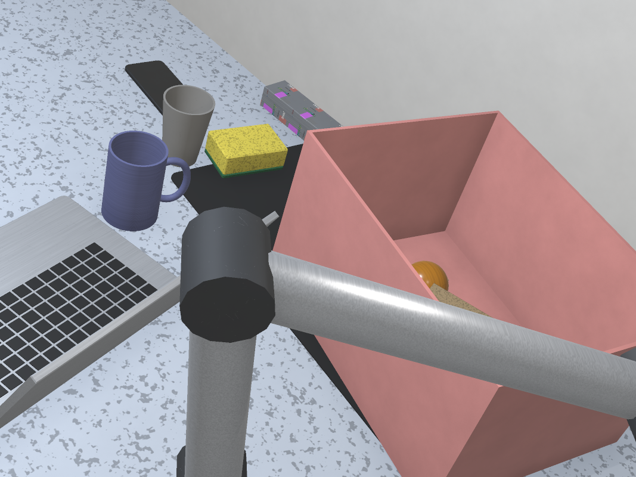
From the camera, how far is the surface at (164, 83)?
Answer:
146.2 centimeters
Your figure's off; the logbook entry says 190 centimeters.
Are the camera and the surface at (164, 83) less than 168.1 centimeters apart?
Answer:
nope
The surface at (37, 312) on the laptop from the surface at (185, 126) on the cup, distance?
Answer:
46.4 centimeters
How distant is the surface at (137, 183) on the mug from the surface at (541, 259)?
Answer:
69.3 centimeters
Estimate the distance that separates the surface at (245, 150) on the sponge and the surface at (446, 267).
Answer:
43.8 centimeters
